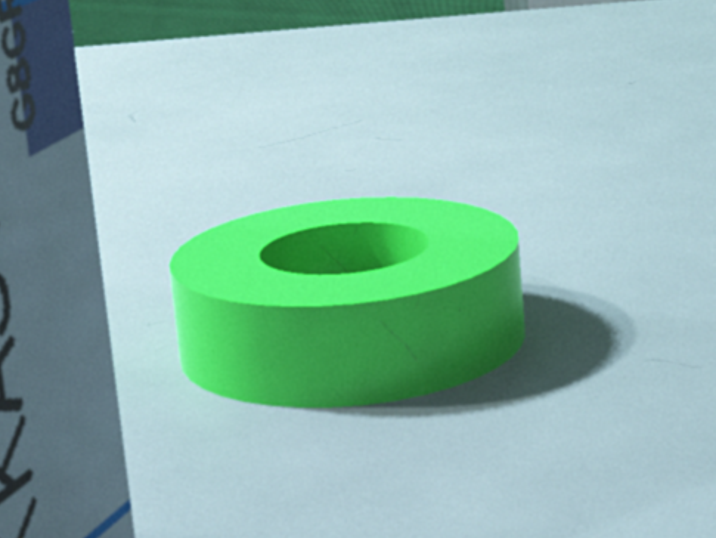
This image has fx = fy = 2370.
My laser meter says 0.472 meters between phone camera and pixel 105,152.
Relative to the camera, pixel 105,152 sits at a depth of 0.472 meters.
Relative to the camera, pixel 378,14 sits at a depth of 2.62 meters.
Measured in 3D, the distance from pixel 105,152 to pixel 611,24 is 0.136 meters.
